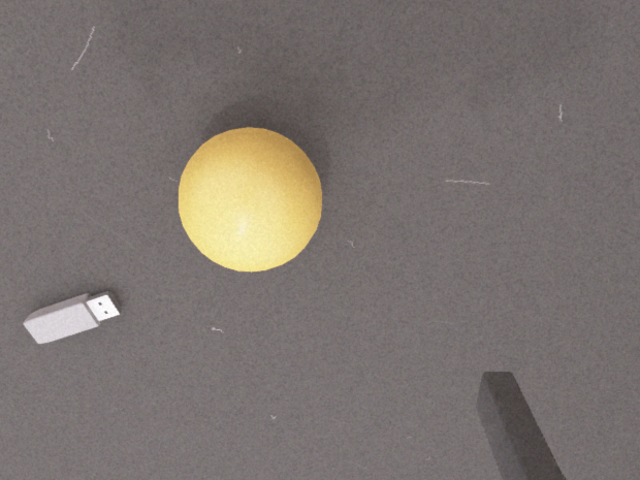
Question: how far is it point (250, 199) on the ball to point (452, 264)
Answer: 11.4 centimetres

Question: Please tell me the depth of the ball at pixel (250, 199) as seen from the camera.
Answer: 18.4 centimetres

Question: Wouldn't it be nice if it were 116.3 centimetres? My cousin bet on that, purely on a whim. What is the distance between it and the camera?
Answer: 18.4 centimetres

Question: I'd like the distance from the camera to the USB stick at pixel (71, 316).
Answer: 26 centimetres

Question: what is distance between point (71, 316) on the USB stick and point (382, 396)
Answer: 16.5 centimetres

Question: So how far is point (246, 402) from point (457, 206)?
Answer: 15.5 centimetres

